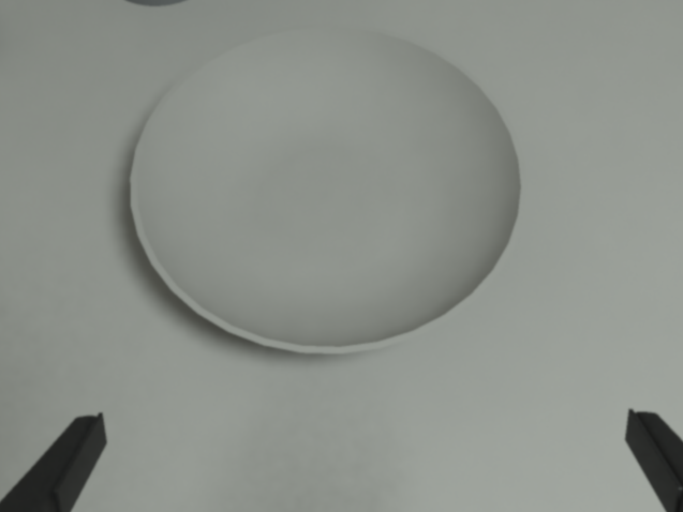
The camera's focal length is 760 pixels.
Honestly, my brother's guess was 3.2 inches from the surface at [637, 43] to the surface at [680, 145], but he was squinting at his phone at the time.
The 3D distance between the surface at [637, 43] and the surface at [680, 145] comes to 2.9 inches.
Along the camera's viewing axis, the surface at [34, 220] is 15.4 inches out.
